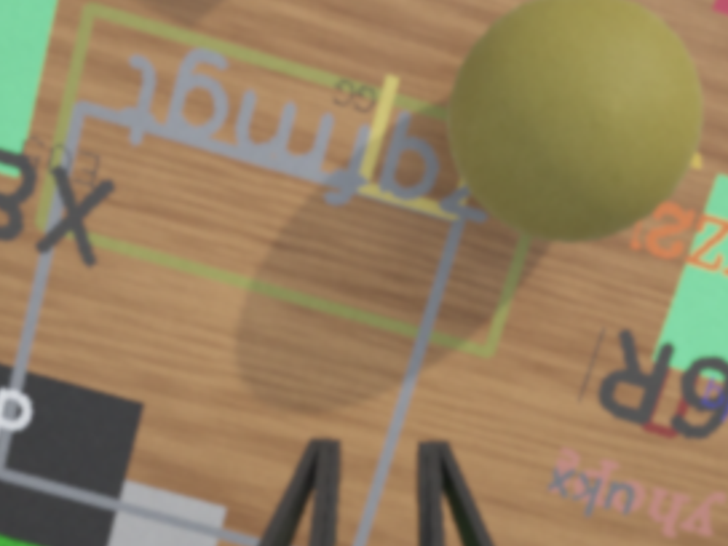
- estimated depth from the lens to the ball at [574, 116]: 4.5 inches
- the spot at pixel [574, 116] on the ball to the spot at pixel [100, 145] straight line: 3.8 inches
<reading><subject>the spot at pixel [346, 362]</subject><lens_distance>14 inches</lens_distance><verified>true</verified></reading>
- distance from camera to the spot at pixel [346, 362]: 14 inches
